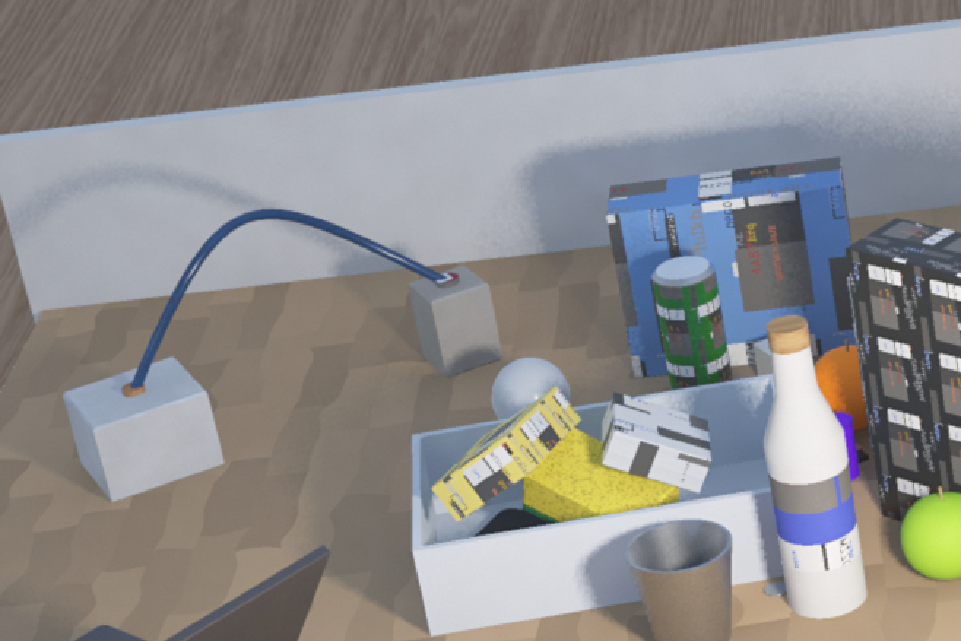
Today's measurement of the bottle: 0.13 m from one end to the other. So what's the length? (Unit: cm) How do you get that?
Actual size ≈ 13.0 cm (your figure)
No estimate is needed, so the answer is 13.0 cm.
